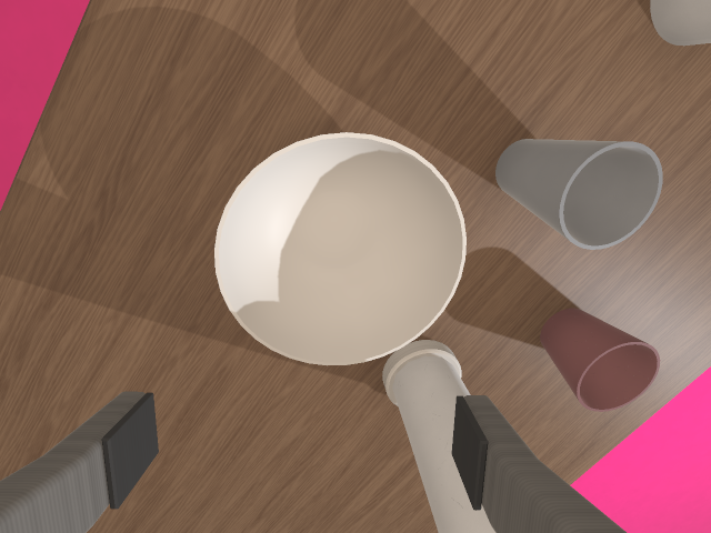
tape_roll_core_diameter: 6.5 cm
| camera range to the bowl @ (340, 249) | 36.7 cm |
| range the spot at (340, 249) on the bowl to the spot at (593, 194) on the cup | 22.1 cm |
